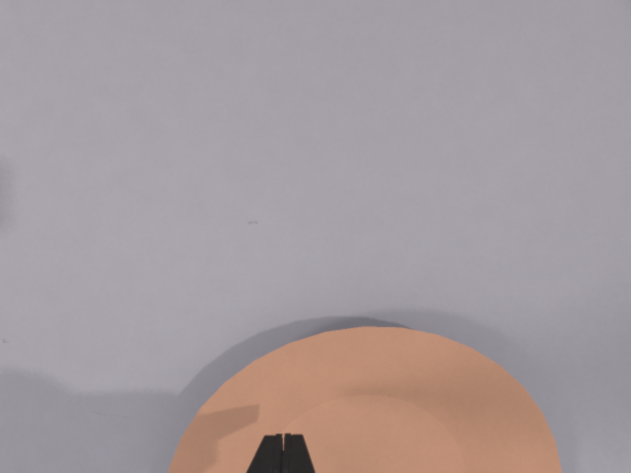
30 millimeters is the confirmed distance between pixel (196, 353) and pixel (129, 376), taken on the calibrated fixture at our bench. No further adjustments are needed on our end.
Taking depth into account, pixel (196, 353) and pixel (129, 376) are 30 millimeters apart.
